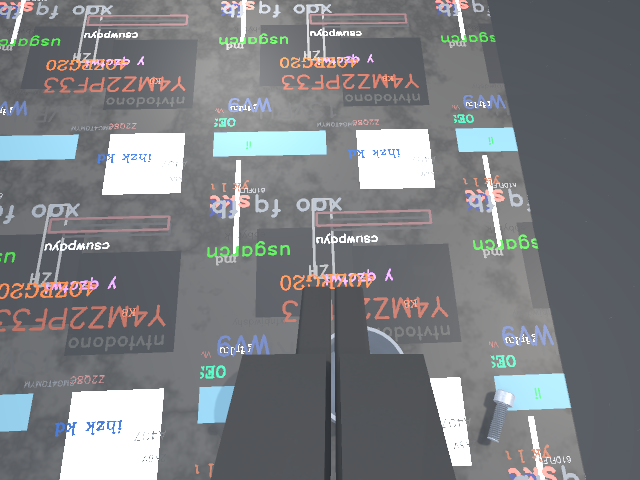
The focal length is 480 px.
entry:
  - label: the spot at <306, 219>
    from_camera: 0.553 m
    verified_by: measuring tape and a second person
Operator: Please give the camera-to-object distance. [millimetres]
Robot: 553
